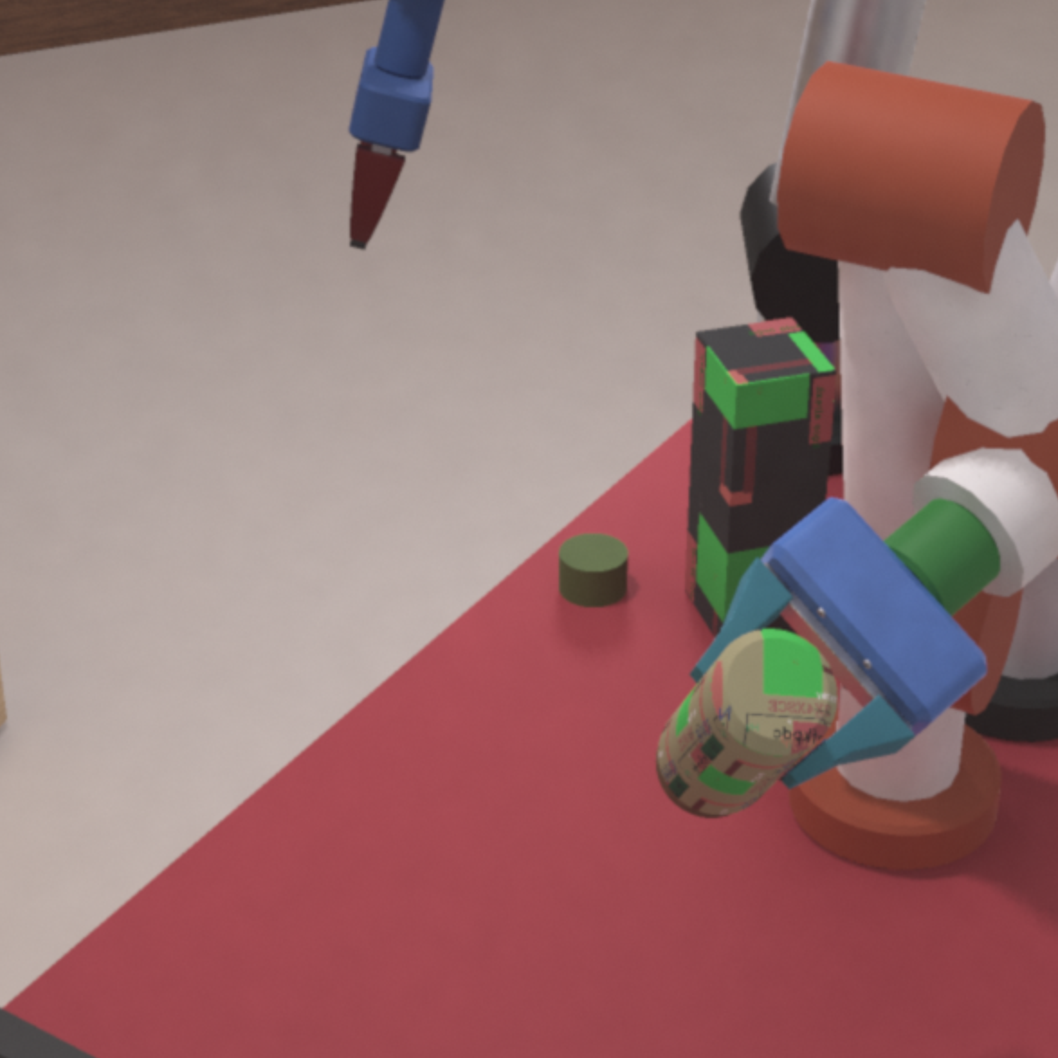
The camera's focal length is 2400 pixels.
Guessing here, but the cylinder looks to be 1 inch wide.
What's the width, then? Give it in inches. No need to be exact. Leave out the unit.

2

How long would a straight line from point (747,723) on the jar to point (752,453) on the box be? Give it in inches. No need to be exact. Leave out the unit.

20

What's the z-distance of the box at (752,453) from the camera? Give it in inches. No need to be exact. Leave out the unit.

63

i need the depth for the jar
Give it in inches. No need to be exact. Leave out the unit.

44

